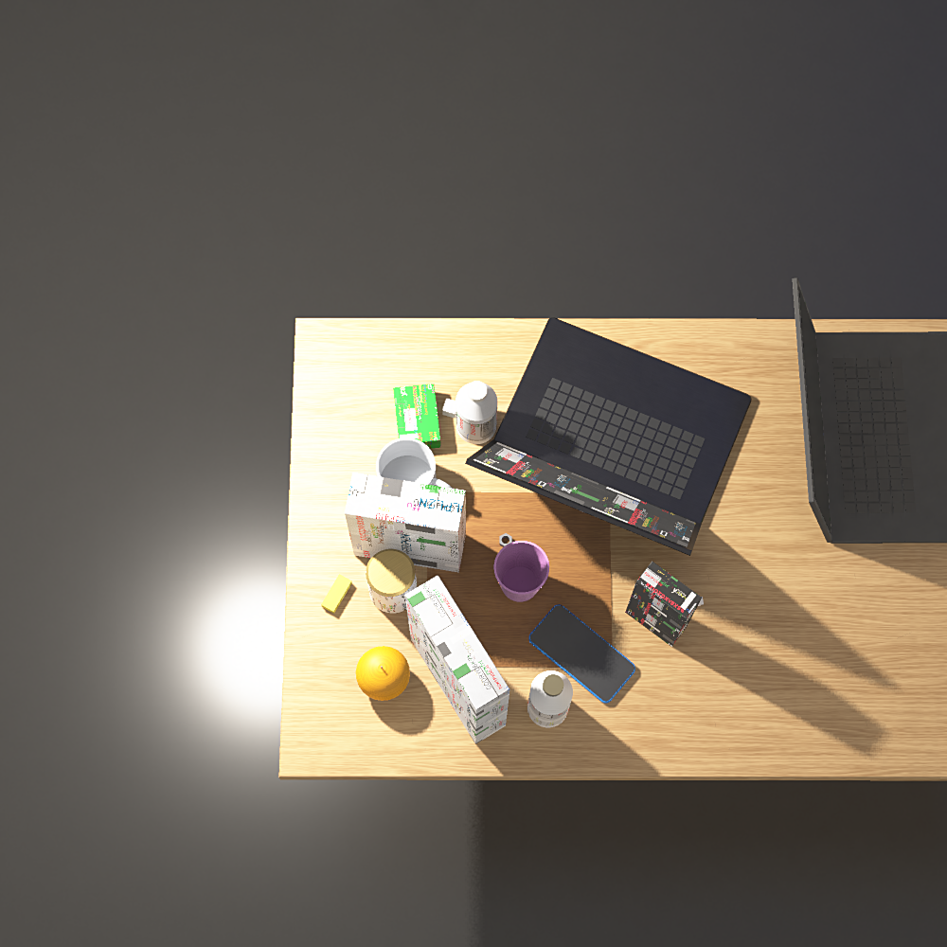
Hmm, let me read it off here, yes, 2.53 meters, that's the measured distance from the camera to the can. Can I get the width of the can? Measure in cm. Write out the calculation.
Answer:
Distance from the camera = 253.0 cm (your figure)
Edge pixels: (367, 585), (415, 576)
Size in the image = √((415 - 367)² + (585 - 576)²) = 49 px
Focal length ≈ 1700 px
Physical size = distance from the camera × size in the image / focal length = 253.0 × 49 / 1700 = 7.3 cm
